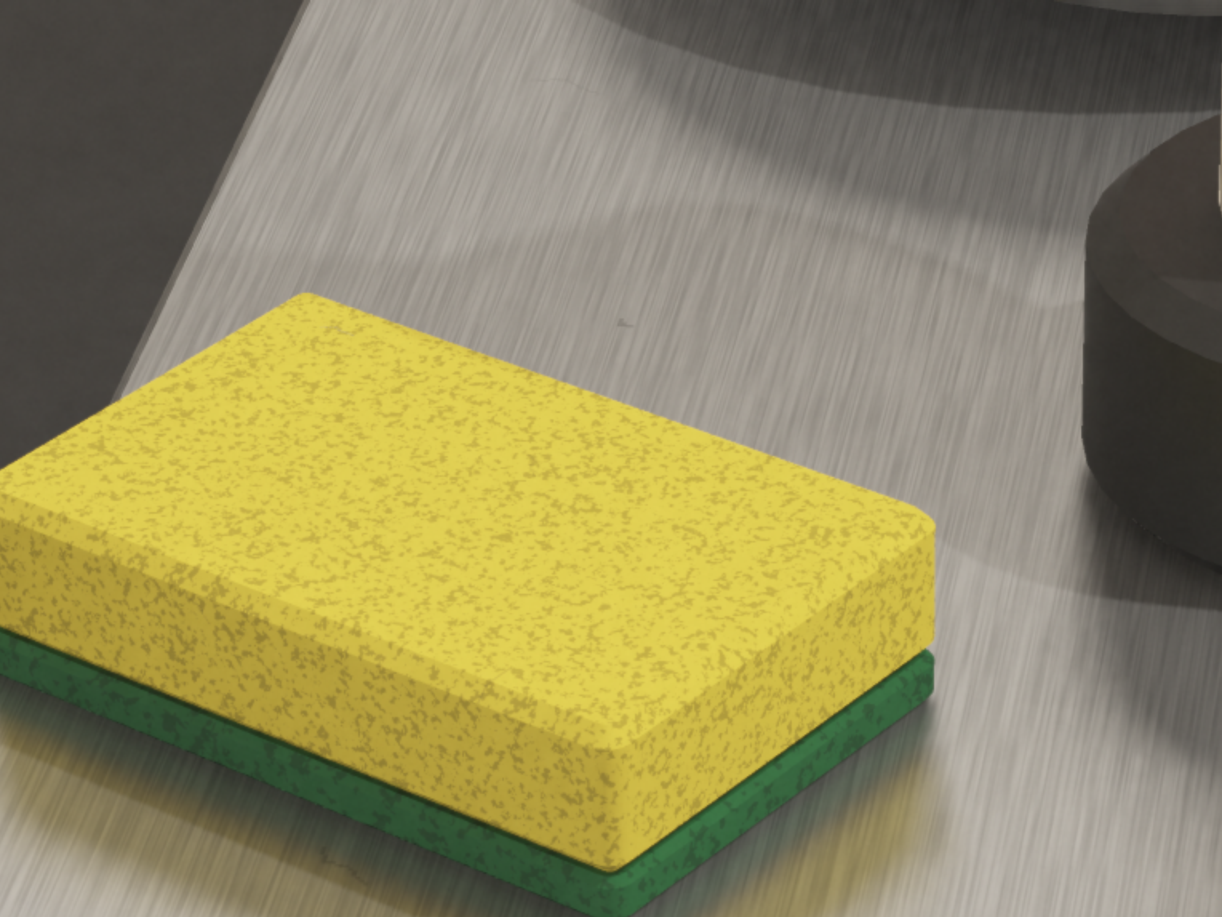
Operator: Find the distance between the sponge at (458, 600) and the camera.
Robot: 0.709 meters
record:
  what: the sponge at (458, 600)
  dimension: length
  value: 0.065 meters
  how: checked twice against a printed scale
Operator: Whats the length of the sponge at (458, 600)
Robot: 0.065 meters
